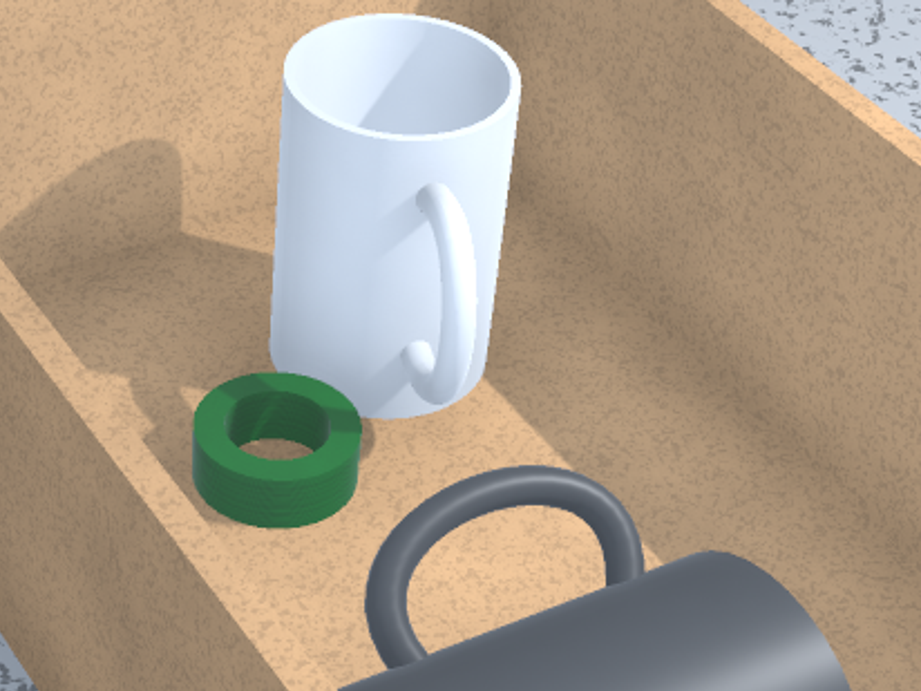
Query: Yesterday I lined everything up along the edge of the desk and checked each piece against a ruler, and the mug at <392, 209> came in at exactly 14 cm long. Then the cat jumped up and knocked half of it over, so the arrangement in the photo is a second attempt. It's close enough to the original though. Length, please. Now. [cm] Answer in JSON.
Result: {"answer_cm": 14}
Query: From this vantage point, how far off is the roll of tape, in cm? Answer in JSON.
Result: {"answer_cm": 78.6}
